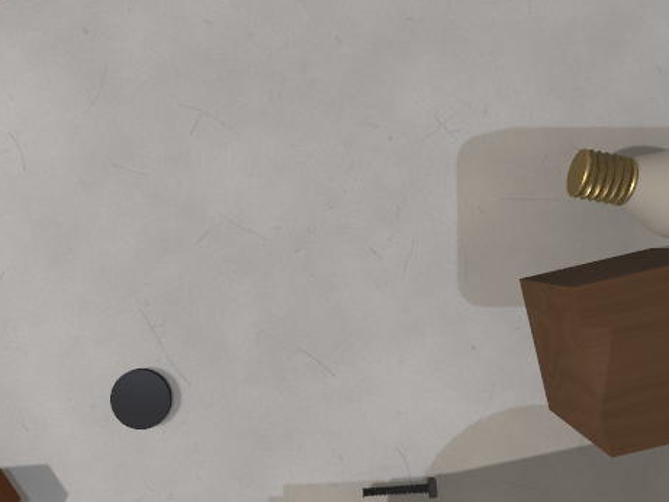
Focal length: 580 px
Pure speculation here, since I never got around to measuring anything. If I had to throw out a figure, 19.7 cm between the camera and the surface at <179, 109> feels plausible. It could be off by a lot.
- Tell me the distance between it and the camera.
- ~17.5 cm
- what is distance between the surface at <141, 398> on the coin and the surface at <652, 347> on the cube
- ~13.9 cm
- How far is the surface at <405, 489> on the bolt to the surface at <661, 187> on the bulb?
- ~11 cm
